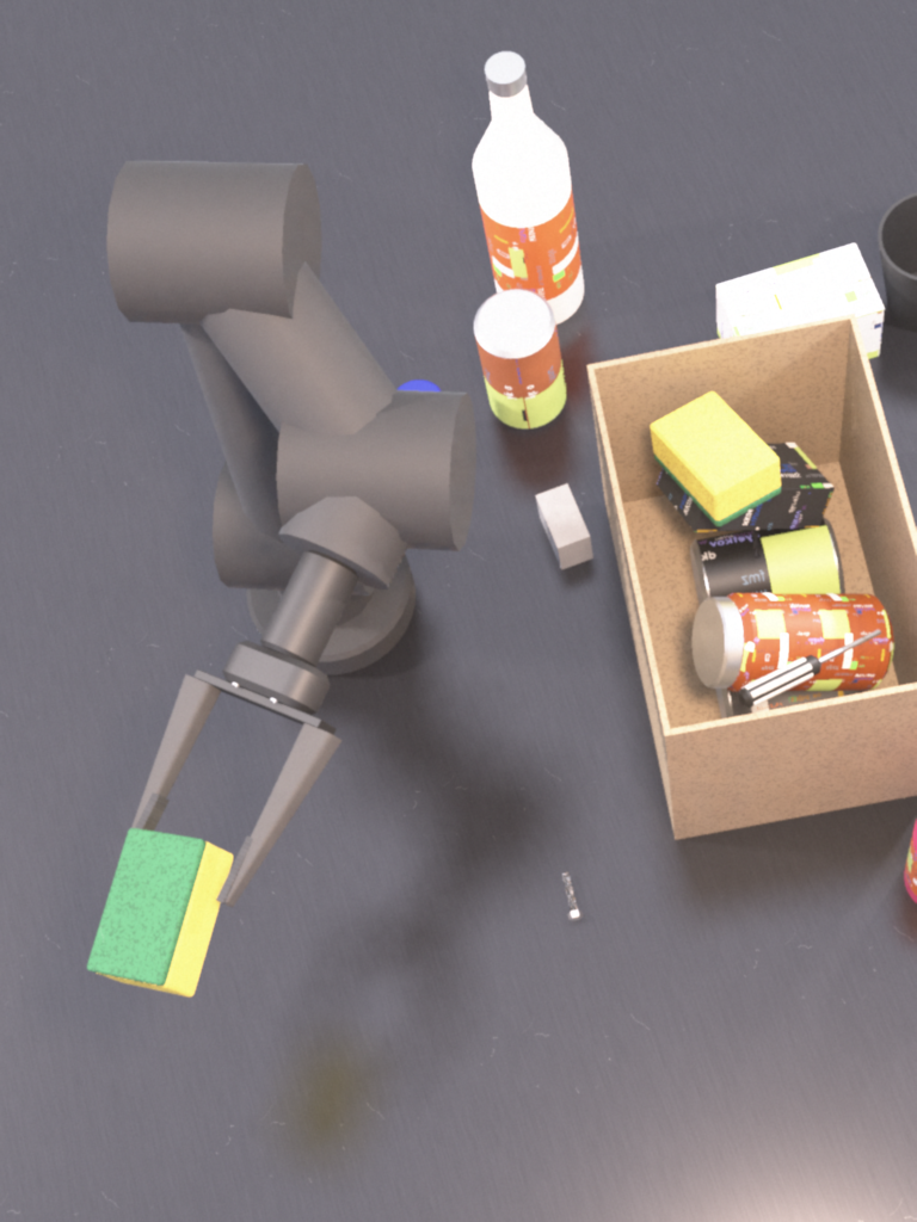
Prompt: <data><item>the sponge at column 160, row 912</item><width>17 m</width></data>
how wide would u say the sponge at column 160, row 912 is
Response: About 0.07 m, going by the photo. Is 17 m a typo?

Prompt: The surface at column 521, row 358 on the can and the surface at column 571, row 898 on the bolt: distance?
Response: approx. 0.43 m

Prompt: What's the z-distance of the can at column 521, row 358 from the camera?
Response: approx. 1.66 m

